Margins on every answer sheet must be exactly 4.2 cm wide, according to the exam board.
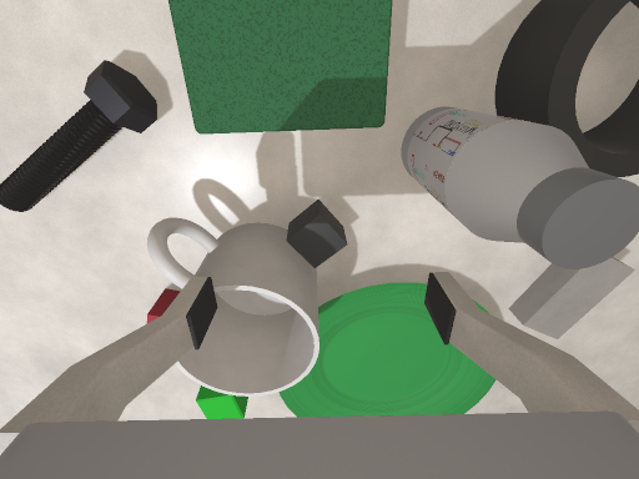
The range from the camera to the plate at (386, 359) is 29 cm.
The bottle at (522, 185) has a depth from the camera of 10.4 cm.
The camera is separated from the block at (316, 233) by 19.8 cm.
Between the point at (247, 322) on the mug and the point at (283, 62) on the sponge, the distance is 18.9 cm.
